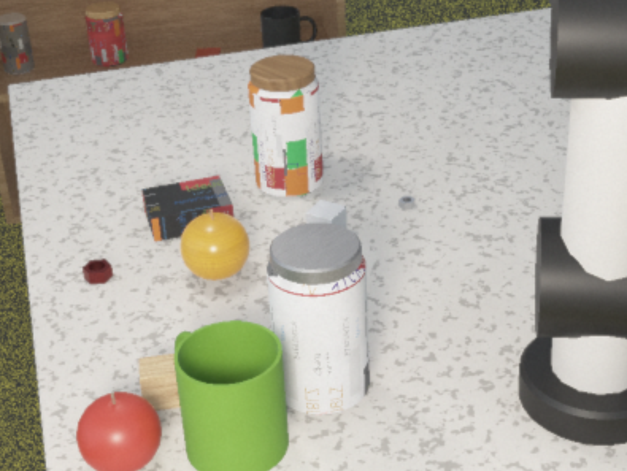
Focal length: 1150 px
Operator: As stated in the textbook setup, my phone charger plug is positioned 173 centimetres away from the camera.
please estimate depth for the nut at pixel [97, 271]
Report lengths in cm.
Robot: About 116.7 centimeters from the camera.
